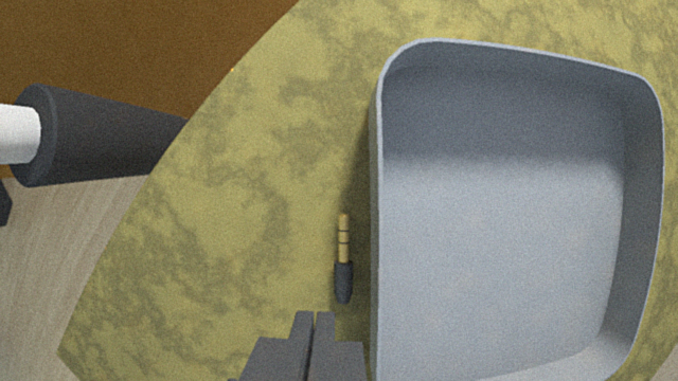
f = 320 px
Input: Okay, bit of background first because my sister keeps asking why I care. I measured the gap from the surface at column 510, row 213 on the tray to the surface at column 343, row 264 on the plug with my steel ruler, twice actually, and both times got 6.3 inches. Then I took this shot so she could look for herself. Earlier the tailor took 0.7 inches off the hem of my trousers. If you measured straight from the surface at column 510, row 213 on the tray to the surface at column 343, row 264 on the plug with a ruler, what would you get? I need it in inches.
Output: 6.3 inches
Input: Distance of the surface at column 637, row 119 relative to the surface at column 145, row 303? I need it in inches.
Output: 22.3 inches
